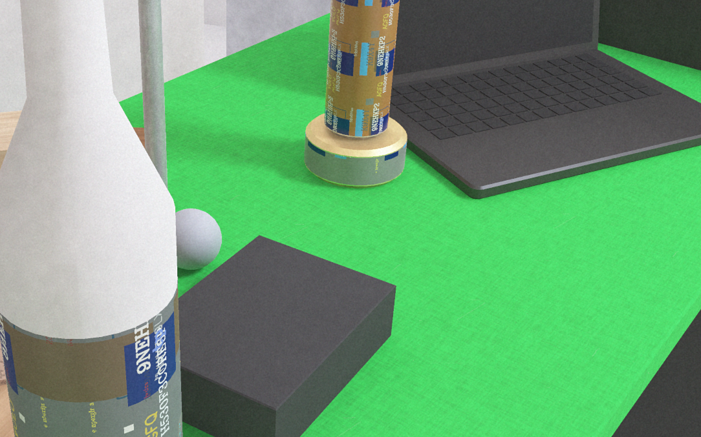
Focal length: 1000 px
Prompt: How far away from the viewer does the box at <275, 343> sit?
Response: The depth is 56.9 cm.

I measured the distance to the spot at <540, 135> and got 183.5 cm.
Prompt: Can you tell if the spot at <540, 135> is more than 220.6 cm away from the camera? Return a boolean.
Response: False

